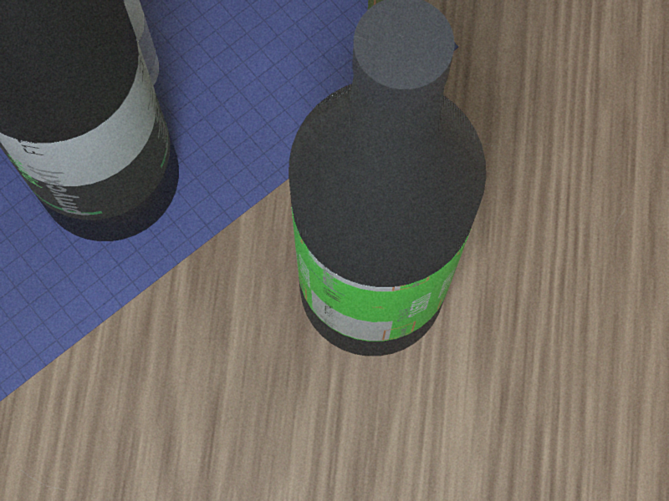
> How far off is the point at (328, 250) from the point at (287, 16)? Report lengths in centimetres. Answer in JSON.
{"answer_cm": 25.8}
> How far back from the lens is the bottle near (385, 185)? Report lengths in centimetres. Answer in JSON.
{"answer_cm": 44.3}
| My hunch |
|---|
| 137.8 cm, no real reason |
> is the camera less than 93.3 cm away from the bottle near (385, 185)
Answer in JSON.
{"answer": true}
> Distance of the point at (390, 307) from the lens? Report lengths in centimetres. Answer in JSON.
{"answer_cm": 54.8}
